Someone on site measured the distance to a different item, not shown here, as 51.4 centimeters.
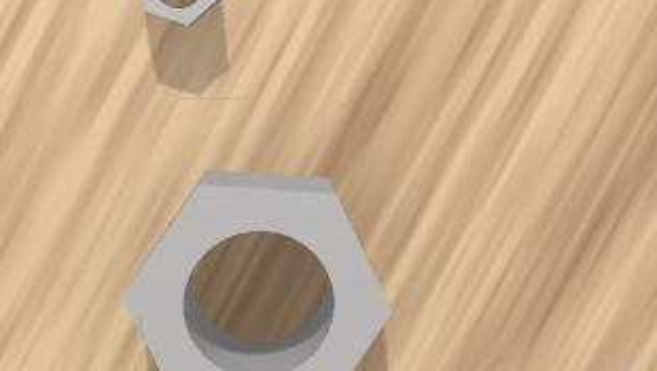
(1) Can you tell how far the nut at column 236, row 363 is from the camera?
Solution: 17.3 centimeters
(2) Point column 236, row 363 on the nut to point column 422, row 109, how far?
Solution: 5.6 centimeters
